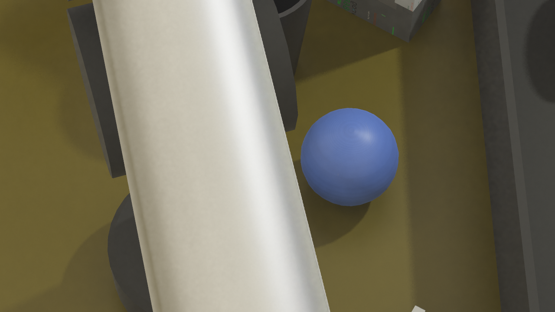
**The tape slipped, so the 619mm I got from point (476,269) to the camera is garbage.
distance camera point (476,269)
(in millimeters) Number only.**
735

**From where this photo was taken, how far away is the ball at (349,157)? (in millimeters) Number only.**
714

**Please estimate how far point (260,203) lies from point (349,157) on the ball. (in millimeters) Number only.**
285

